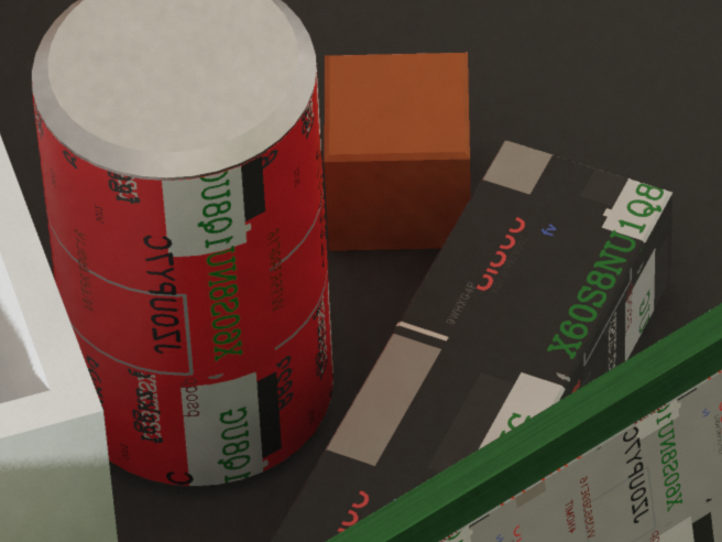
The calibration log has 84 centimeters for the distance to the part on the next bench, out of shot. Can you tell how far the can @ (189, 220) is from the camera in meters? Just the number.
1.121

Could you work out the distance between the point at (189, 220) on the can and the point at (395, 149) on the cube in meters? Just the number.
0.114

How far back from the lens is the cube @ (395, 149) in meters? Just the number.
1.223

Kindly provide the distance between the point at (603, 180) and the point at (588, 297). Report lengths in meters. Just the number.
0.039

